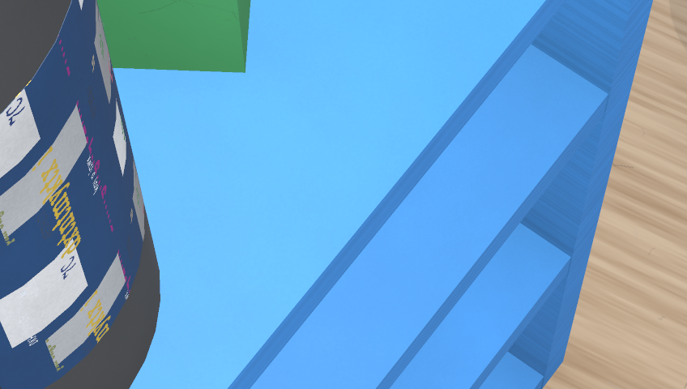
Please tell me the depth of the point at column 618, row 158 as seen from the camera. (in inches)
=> 38
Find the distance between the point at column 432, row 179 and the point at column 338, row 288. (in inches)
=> 2
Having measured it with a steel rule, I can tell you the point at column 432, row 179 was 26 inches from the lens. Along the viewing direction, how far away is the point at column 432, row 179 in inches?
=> 26
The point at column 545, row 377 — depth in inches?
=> 36
